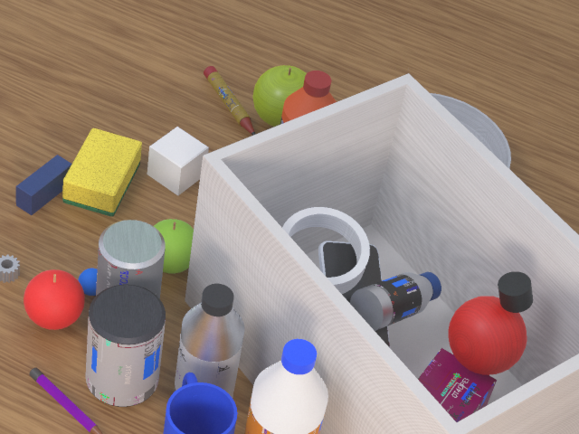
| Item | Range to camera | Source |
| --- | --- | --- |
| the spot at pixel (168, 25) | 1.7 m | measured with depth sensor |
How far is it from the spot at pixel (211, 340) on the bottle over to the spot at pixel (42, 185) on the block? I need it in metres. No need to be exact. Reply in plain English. A string stretched from the spot at pixel (211, 340) on the bottle to the spot at pixel (42, 185) on the block would measure 0.3 m.
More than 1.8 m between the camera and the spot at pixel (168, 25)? No
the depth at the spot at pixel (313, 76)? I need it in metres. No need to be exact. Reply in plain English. The camera sees the spot at pixel (313, 76) at a depth of 1.5 m.
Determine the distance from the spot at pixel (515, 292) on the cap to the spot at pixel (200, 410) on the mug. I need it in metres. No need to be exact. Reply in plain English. As the crow flies, the spot at pixel (515, 292) on the cap to the spot at pixel (200, 410) on the mug is 0.3 m.
